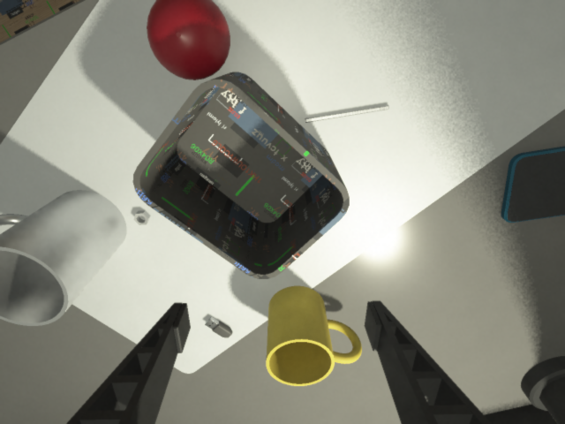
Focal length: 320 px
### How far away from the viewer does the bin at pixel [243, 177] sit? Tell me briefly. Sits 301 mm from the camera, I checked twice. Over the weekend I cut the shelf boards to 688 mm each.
301 mm.

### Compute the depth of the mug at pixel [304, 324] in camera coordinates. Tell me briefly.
312 mm.

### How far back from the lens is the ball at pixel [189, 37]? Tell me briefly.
202 mm.

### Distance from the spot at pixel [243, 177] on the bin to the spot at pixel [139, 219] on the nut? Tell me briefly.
Straight line: 117 mm.

